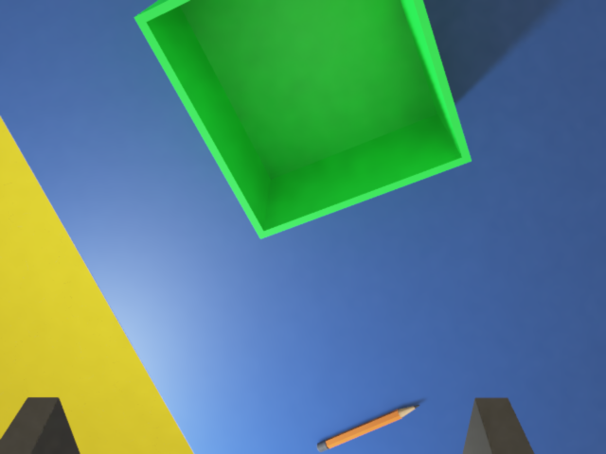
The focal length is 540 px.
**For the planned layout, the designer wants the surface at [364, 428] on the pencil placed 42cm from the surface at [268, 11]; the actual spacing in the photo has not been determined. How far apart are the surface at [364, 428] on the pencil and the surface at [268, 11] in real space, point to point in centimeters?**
Around 36.4cm, point to point.

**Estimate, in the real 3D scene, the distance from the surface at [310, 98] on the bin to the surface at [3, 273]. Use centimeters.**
About 153.5cm apart.

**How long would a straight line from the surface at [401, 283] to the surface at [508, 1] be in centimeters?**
Roughly 20.5cm.

